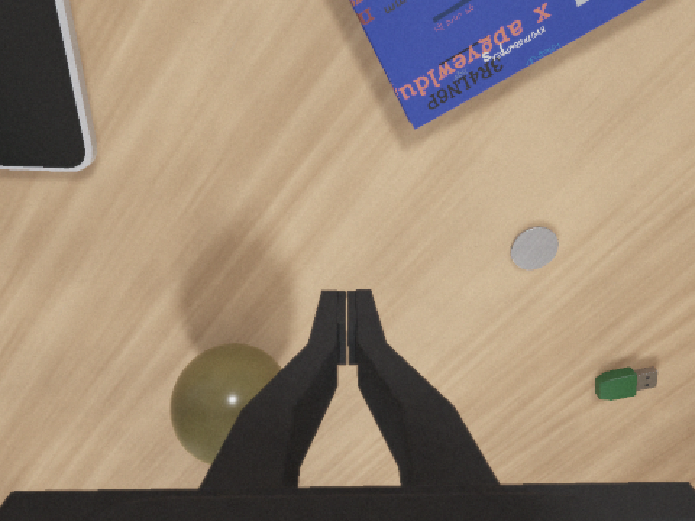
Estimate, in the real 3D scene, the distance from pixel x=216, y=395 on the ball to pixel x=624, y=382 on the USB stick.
8.5 inches.
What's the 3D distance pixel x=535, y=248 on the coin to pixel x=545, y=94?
2.8 inches.
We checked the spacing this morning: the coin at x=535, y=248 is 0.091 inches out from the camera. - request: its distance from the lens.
That 0.091 inches doesn't fit this picture. I'd estimate 9 inches.
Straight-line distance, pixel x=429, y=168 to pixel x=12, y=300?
8.2 inches.
